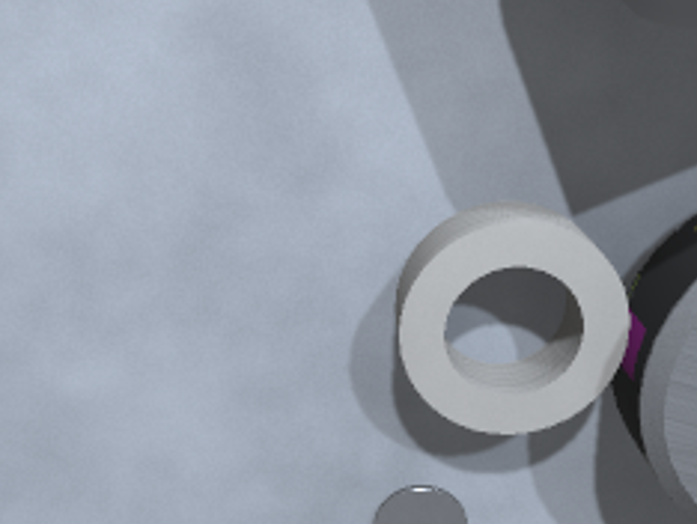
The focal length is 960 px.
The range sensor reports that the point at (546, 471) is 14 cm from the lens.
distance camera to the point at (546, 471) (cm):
14
